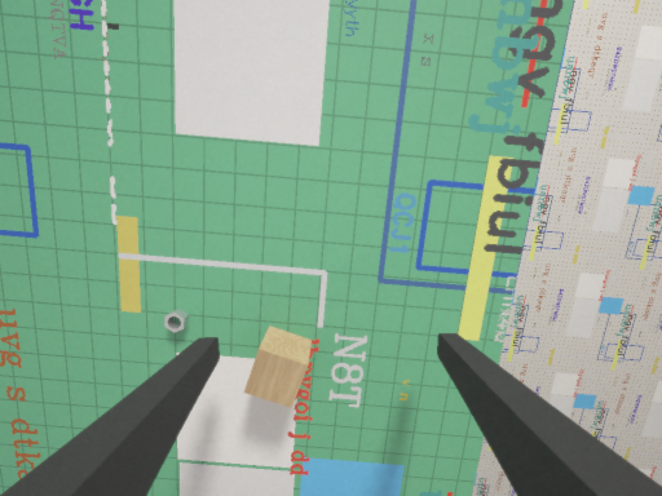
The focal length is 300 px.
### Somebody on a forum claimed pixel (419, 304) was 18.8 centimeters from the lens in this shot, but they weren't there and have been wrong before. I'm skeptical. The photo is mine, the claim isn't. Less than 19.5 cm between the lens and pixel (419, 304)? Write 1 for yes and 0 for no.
1

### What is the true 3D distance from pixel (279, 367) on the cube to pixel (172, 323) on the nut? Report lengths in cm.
About 6.4 cm.

